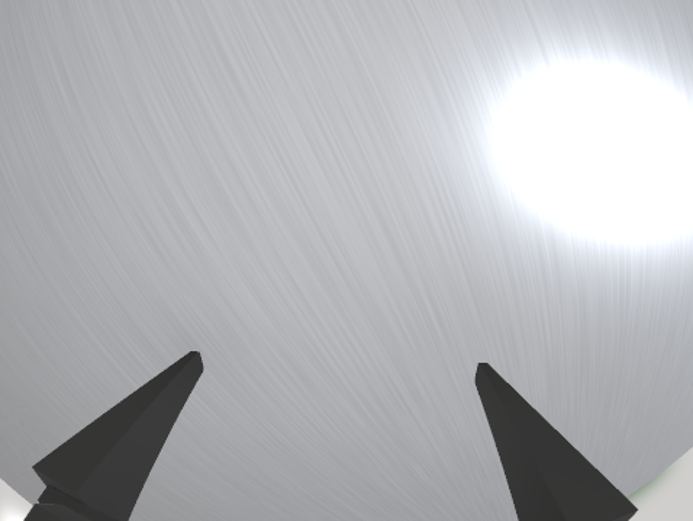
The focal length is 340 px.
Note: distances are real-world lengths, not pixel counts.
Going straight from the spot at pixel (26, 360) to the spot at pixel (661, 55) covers 31.4 centimetres.
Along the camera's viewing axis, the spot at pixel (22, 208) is 8.6 centimetres out.
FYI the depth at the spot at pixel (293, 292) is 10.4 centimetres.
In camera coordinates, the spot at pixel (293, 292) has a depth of 10.4 centimetres.
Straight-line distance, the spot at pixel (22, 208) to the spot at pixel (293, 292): 11.3 centimetres.
